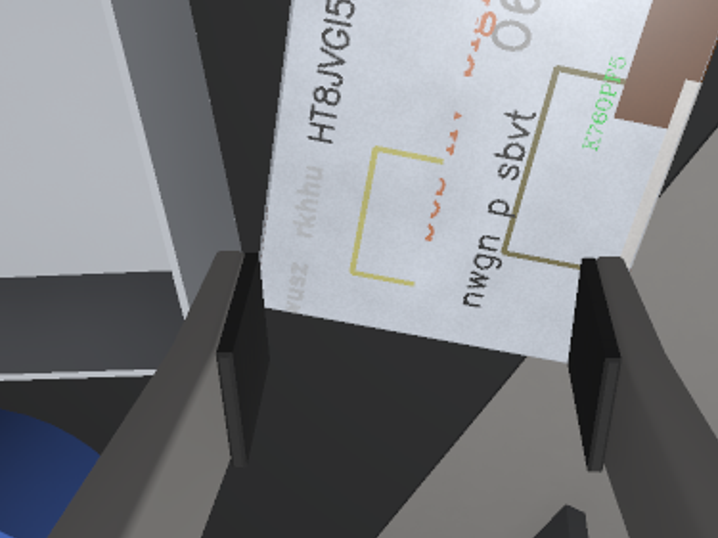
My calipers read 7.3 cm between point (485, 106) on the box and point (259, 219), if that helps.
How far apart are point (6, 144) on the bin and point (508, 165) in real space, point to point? ~11.1 cm.
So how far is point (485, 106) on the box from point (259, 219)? 7.3 cm.
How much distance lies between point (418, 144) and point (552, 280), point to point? ~3.7 cm.
